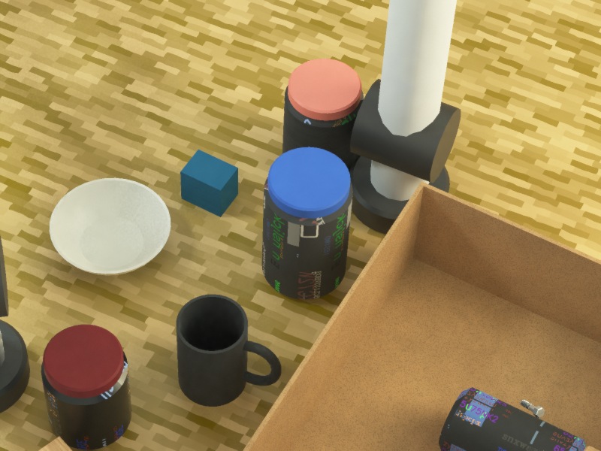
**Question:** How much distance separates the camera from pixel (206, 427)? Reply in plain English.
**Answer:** It's 5.3 ft away.

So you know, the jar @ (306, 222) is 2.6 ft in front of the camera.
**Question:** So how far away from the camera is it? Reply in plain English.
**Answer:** I'll go with the given 2.6 ft.

